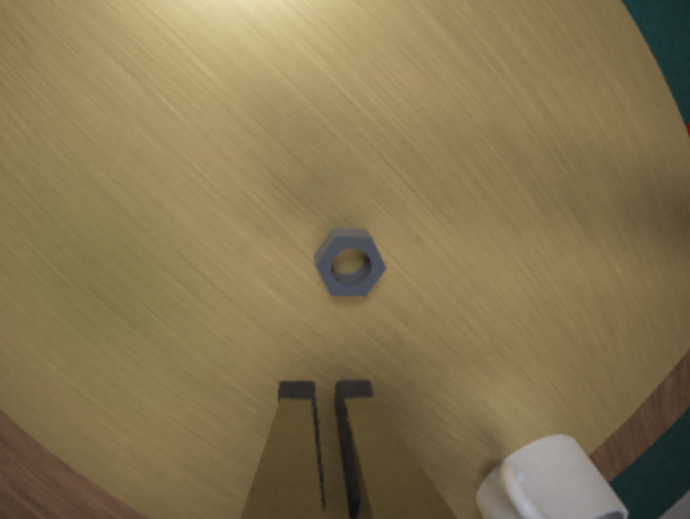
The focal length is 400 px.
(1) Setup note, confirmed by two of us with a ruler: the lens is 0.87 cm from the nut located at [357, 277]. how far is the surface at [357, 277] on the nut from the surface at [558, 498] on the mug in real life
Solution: 19.1 cm.
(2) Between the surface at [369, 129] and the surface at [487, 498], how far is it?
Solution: 25.1 cm.
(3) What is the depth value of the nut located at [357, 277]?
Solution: Roughly 17.3 cm. The 0.87 cm figure must have the wrong number or unit.
